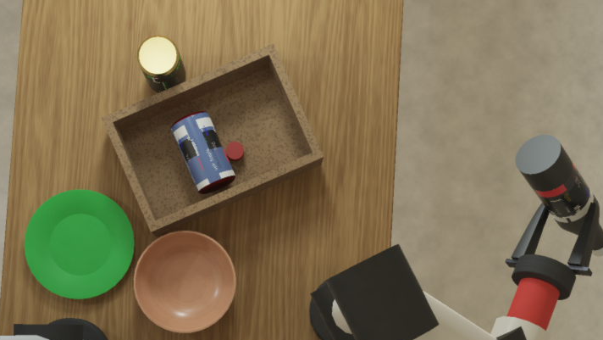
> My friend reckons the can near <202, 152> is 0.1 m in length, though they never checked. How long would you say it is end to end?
0.13 m.
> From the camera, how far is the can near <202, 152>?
1.55 m.
